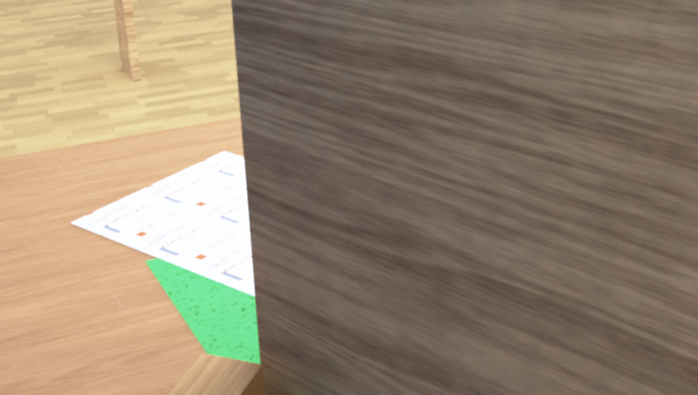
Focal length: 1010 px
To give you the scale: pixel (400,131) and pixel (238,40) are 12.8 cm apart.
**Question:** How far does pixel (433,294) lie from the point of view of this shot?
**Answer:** 54.9 cm.

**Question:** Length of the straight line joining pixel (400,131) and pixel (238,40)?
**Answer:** 12.8 cm.

